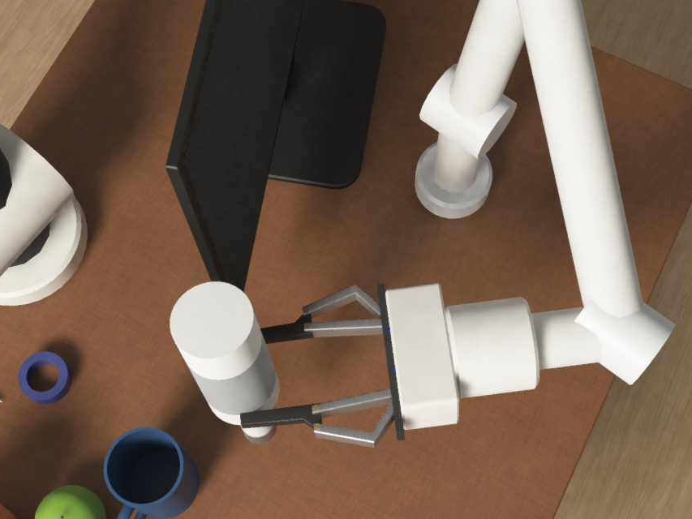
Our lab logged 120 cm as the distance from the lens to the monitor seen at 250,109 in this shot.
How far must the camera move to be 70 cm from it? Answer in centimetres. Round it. 50 cm
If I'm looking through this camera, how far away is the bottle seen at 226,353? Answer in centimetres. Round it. roughly 103 cm
